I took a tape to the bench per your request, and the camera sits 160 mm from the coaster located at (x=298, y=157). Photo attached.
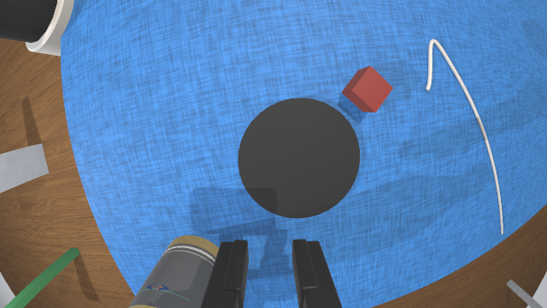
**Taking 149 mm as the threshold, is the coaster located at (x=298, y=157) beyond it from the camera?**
yep

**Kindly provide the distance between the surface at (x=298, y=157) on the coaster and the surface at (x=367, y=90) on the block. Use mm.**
67 mm

